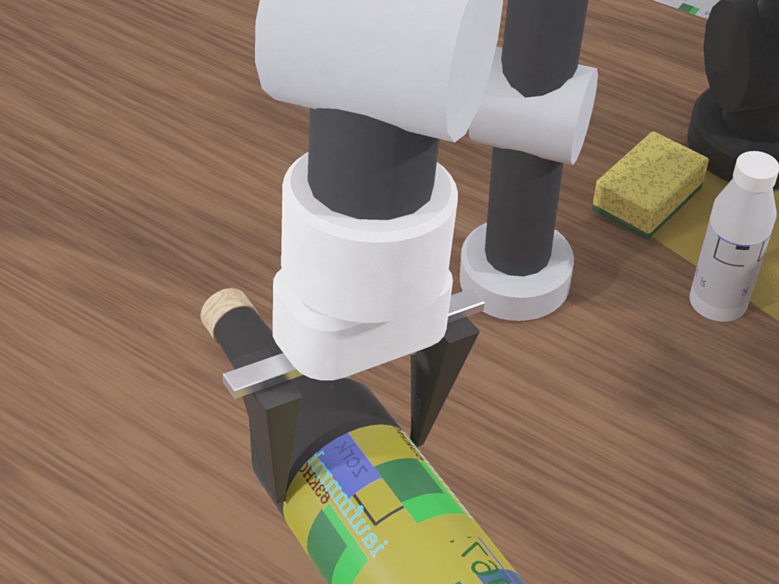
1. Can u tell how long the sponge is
About 0.094 m, I think.
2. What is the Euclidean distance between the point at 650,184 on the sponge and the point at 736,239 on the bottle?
Estimated: 0.139 m.
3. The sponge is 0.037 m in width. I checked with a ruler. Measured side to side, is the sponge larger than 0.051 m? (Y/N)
N
